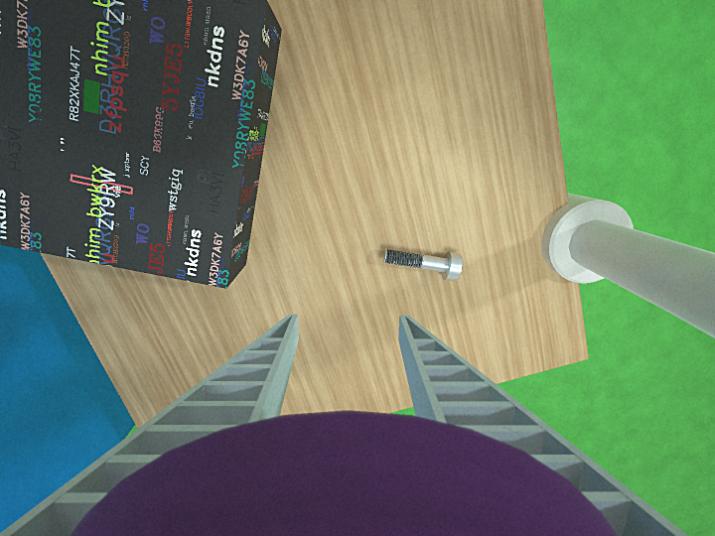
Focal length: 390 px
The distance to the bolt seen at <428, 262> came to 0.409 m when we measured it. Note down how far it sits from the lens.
0.409 m.
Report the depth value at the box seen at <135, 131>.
Approx. 0.31 m.
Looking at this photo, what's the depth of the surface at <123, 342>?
Approx. 0.447 m.
